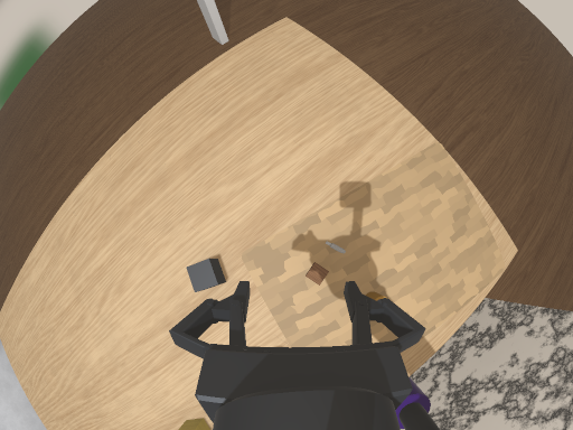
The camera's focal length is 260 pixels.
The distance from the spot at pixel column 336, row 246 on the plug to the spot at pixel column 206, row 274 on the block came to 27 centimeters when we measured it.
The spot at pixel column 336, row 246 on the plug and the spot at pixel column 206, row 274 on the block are 27 centimeters apart.
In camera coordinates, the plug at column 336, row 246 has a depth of 52 centimeters.
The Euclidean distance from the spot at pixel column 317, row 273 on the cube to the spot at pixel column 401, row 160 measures 33 centimeters.
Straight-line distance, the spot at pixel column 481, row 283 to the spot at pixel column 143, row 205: 86 centimeters.
